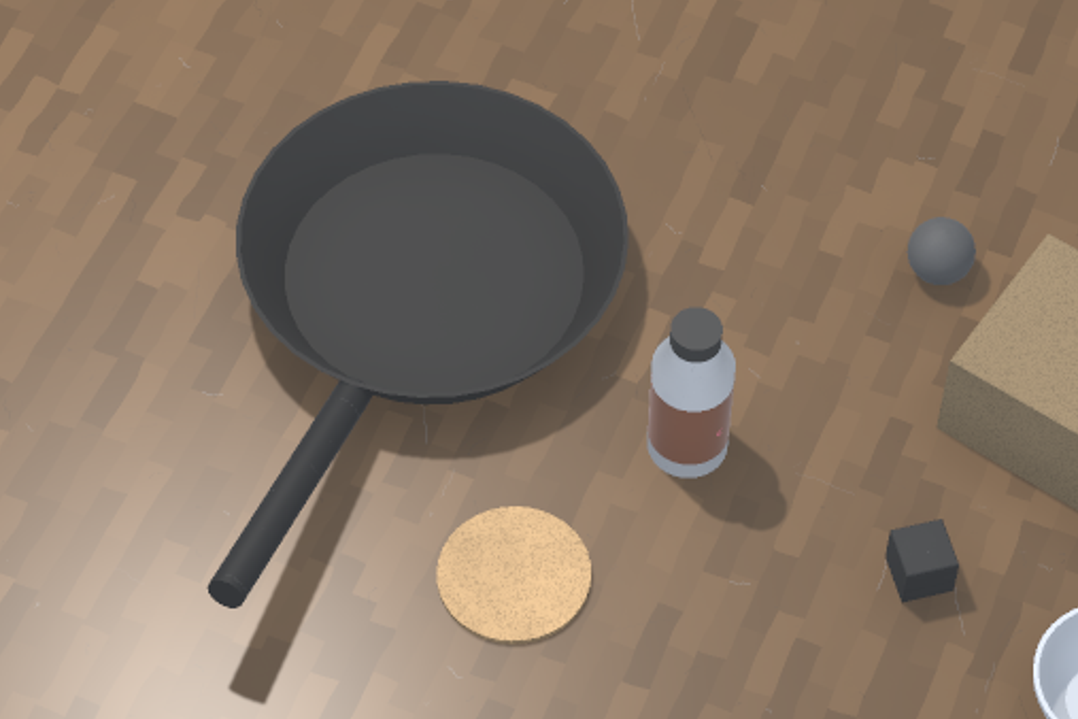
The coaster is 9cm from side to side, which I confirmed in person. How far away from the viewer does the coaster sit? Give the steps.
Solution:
True size = 9.0 cm (given)
Opposite edges: (436, 575), (590, 575)
Apparent size = 590 − 436 = 154 px
Focal length ≈ 3080 px
Depth = focal length × true size ÷ apparent size = 3080 × 9.0 ÷ 154 = 180.0 cm
